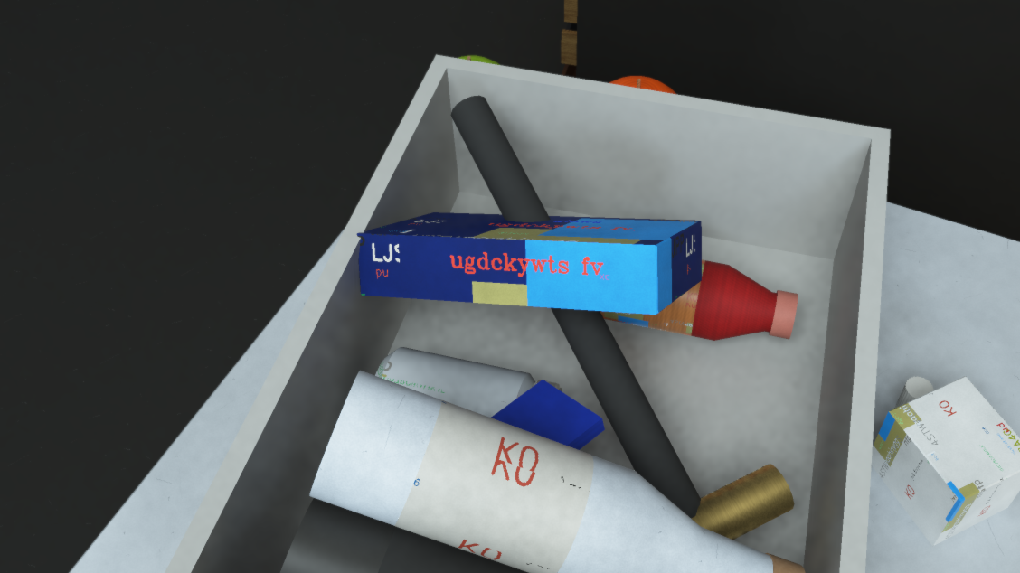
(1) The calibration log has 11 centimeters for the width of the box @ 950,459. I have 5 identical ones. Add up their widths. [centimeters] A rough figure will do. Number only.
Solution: 55
